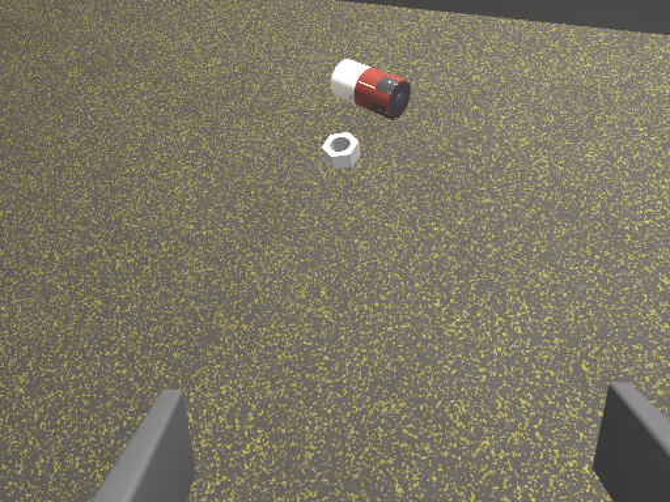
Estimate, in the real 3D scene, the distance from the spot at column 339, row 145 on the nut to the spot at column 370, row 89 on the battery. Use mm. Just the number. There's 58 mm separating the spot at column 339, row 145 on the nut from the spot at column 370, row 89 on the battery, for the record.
58

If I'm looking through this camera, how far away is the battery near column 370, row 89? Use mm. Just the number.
453

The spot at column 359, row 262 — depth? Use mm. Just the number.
384

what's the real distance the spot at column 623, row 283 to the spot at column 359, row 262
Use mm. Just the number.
183

